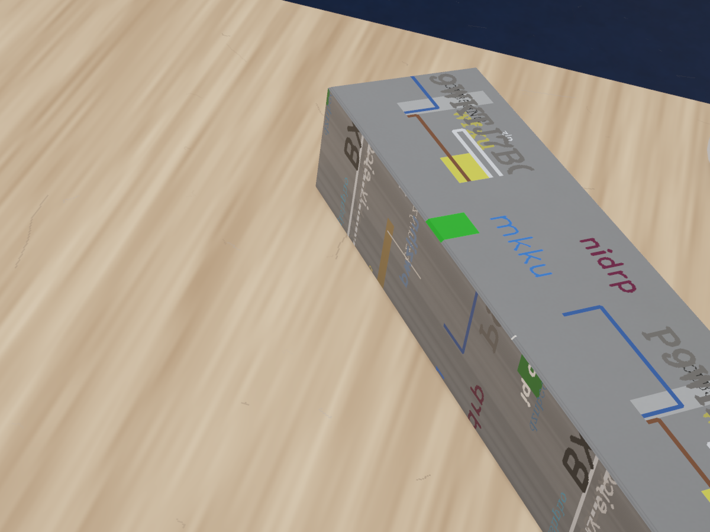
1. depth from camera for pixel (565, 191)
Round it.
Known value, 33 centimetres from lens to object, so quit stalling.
33 centimetres
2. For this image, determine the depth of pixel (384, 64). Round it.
43 centimetres
